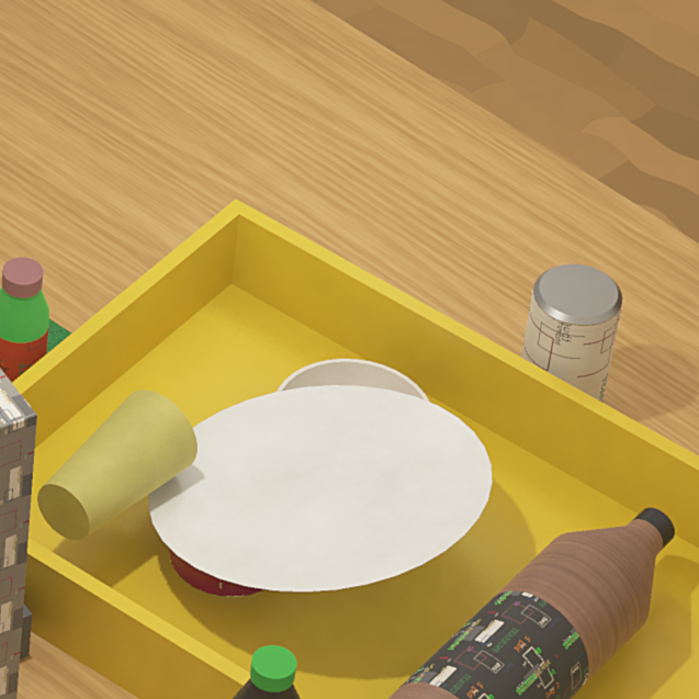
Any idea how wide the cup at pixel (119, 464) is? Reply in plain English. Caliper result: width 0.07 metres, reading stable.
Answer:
Width-wise, the cup at pixel (119, 464) comes in at 0.07 metres.
